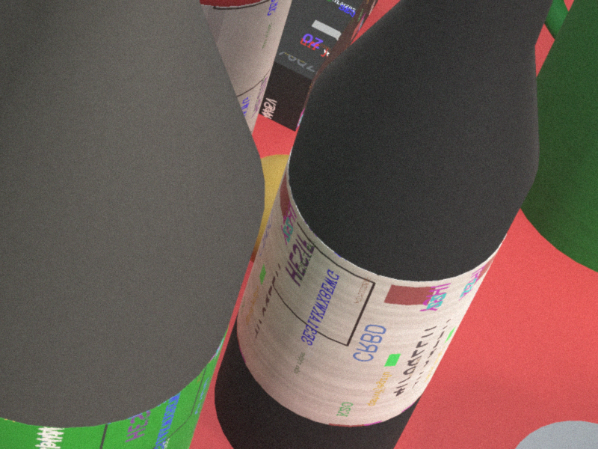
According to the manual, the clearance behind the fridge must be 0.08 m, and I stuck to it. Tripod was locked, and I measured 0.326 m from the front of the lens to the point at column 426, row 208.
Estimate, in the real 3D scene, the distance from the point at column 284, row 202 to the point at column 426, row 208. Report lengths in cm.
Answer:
4 cm
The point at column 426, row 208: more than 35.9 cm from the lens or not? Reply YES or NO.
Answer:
NO
